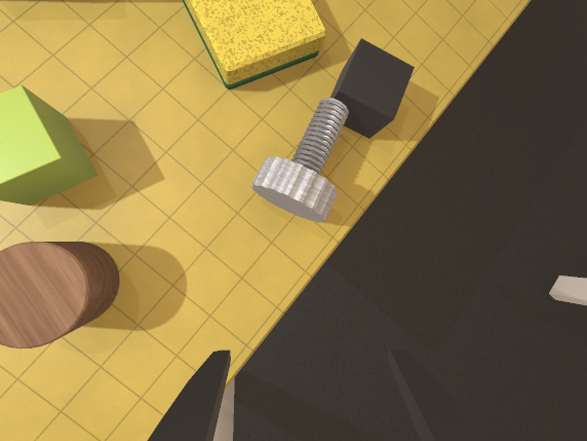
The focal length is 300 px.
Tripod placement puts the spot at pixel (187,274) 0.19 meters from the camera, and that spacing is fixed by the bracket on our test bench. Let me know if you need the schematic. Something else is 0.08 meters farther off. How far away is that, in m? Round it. 0.27 meters
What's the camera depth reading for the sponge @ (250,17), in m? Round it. 0.18 meters
